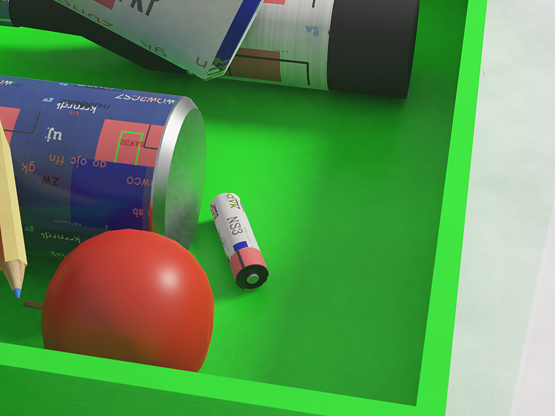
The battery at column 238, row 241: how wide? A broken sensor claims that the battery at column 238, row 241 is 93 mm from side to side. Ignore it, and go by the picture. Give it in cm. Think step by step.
Distance from the camera ≈ 46.5 cm
Endpoints: (223, 246), (253, 235)
Span in pixels = sqrt((253 - 223)^2 + (246 - 235)^2) = 32 px
Focal length ≈ 1090 px
Physical span = distance from the camera * span in pixels / focal length = 46.5 * 32 / 1090 = 1.4 cm
